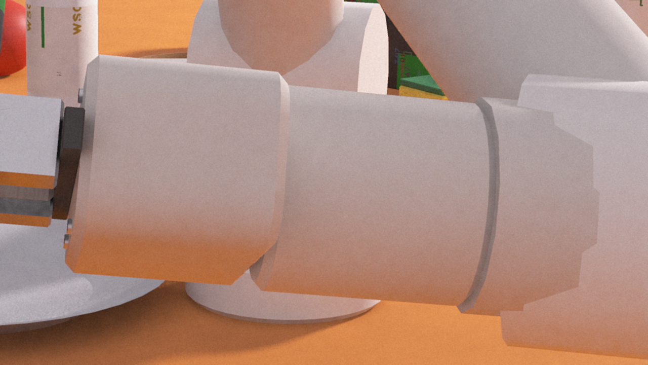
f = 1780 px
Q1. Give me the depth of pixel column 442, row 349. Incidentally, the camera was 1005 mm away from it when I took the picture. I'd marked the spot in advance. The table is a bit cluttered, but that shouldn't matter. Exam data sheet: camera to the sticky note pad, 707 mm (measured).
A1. 1005 mm

